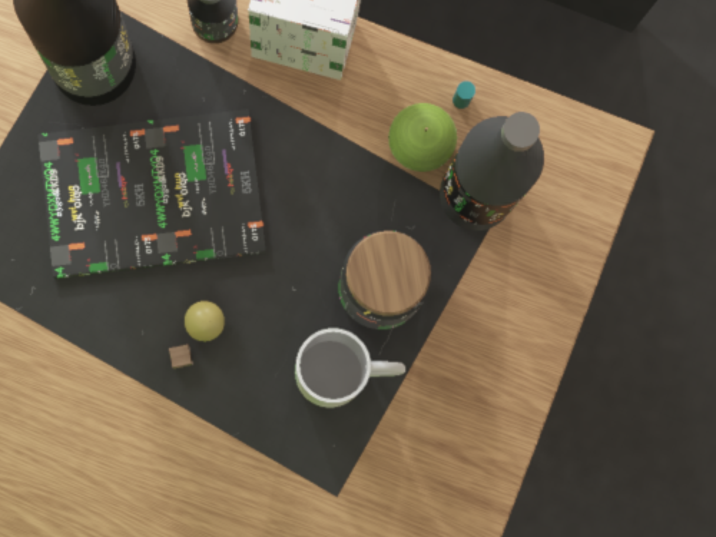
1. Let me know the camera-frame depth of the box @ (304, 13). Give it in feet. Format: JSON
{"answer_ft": 4.8}
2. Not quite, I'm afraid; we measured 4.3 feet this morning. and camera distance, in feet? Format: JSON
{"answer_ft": 4.3}
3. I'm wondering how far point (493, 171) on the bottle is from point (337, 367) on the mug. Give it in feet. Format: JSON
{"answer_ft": 0.9}
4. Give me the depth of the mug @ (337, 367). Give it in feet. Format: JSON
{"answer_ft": 4.6}
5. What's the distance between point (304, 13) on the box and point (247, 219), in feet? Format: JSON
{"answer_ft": 0.7}
